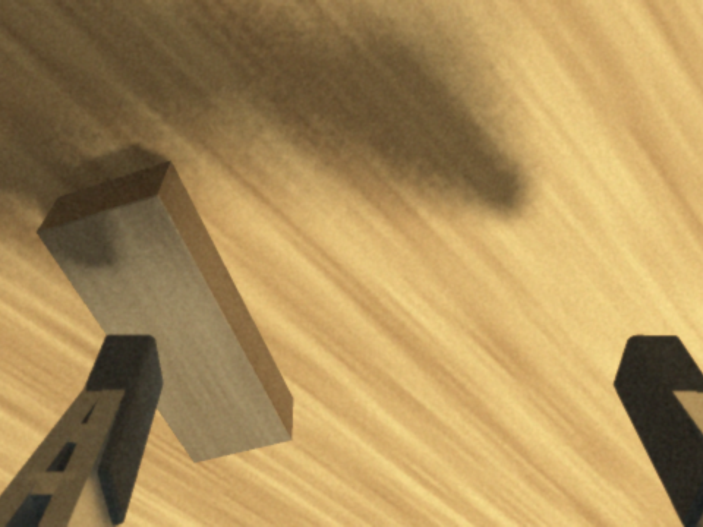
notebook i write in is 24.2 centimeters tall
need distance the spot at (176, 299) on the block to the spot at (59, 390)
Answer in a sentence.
They're about 5.7 centimeters apart.
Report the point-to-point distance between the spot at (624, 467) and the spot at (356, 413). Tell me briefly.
About 7.9 centimeters, straight-line.
